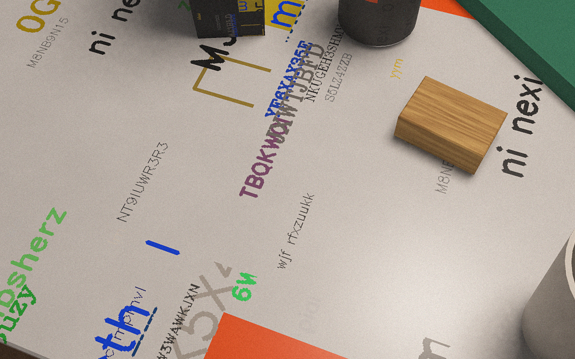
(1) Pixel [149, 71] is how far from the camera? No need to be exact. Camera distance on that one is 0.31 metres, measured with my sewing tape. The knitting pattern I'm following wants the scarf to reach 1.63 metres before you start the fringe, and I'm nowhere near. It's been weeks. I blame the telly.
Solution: 0.31 metres
